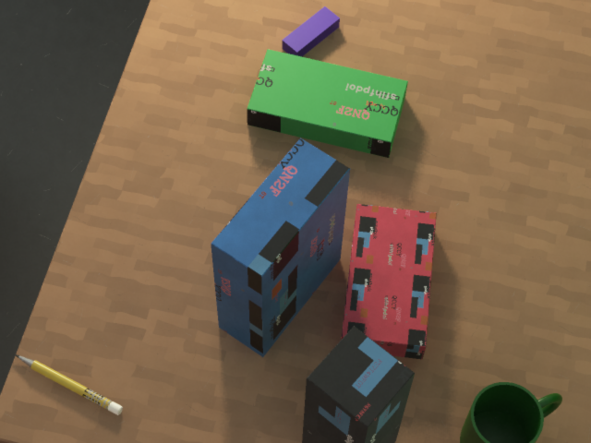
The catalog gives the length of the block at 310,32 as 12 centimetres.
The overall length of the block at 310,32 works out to 12 centimetres.
